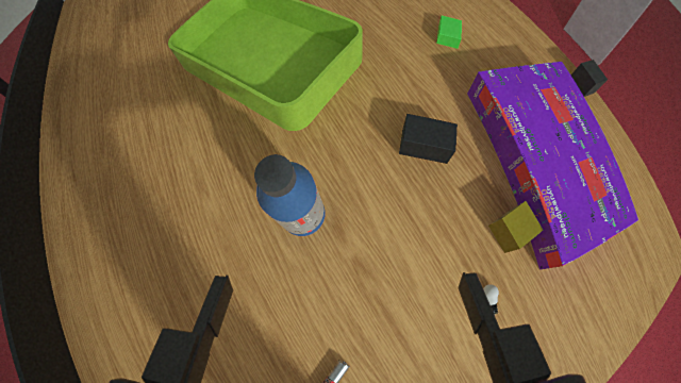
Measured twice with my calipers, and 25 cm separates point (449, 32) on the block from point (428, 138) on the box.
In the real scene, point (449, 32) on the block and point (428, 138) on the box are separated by 25 cm, point to point.
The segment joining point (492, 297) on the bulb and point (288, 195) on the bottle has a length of 29.4 cm.
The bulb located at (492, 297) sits 36 cm from the camera.
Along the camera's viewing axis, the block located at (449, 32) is 49.1 cm out.
